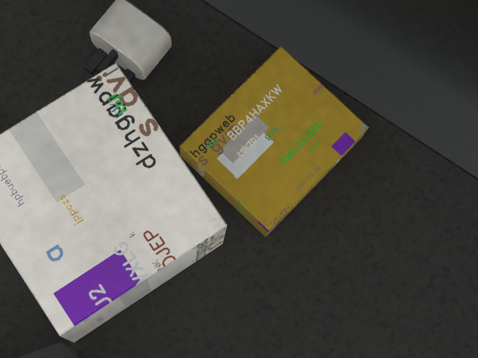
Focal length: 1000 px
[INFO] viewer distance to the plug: 599 millimetres
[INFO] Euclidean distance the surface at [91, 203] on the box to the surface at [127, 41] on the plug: 114 millimetres
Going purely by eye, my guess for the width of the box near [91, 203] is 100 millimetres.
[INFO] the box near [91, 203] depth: 538 millimetres
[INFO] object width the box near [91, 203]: 105 millimetres
